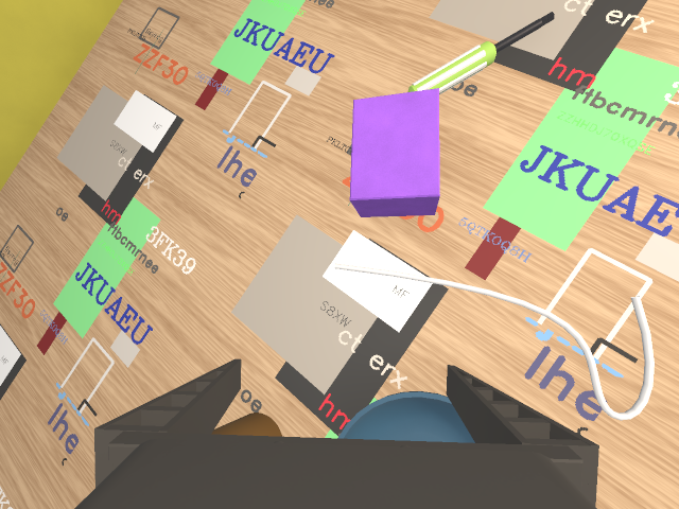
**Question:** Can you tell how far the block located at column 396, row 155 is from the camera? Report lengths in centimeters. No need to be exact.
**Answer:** 20 cm

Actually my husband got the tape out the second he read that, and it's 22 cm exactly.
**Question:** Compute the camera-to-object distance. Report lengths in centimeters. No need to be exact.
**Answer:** 22 cm

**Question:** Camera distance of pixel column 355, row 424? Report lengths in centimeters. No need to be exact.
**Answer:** 22 cm

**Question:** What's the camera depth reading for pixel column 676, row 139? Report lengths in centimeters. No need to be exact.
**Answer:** 22 cm

